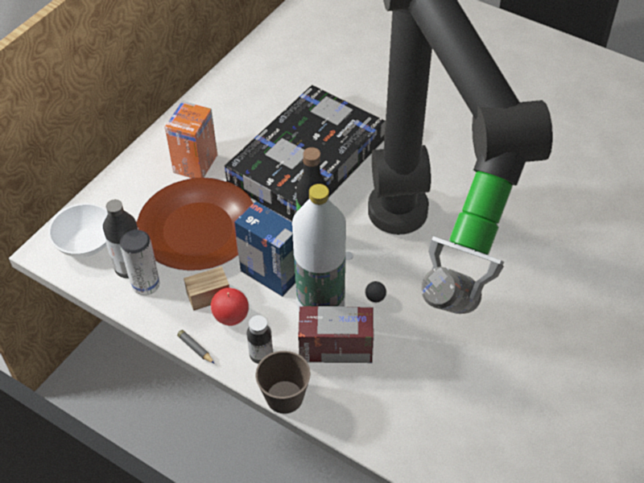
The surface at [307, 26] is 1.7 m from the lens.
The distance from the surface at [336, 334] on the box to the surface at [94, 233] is 0.41 m.
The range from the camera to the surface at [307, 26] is 1.7 m.
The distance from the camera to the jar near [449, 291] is 1.04 m.
